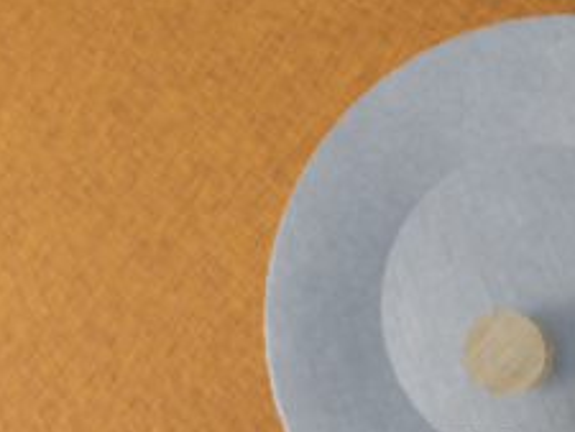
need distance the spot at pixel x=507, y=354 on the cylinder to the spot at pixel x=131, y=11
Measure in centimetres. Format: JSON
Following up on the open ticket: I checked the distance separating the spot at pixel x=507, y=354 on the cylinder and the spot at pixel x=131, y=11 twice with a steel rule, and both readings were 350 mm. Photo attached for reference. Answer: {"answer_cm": 35}
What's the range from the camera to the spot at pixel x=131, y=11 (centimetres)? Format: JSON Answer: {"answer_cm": 45.3}
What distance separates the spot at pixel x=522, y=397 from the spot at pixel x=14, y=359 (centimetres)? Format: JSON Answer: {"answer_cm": 33.4}
